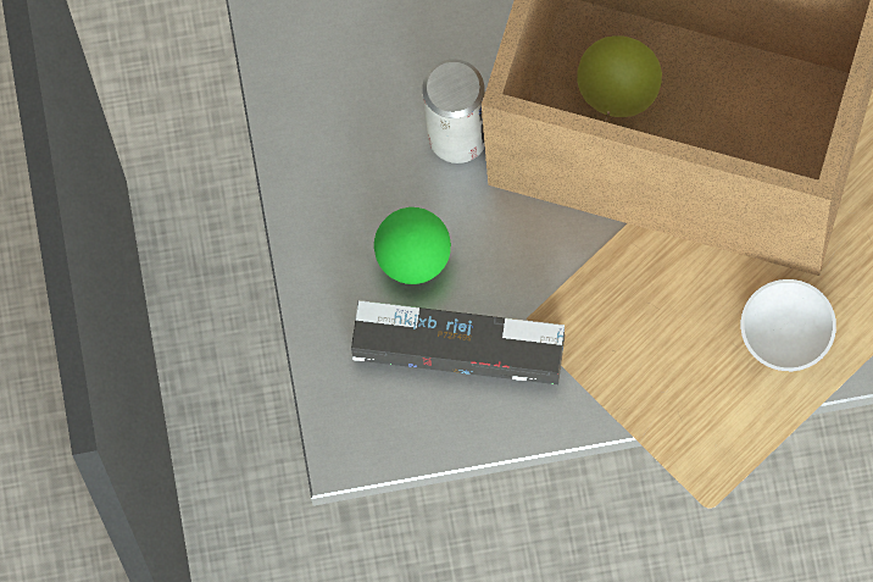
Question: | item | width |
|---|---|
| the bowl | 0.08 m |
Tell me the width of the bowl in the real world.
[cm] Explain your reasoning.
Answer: Real span = 8.0 cm (as stated)
So the width is 8.0 cm.
